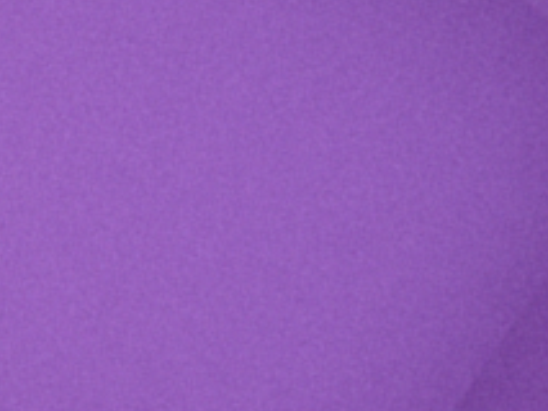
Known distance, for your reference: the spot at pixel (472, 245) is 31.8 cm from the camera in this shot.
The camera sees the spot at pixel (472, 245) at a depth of 31.8 cm.
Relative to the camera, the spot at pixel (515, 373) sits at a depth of 32.2 cm.
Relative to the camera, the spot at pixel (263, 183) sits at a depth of 28.9 cm.
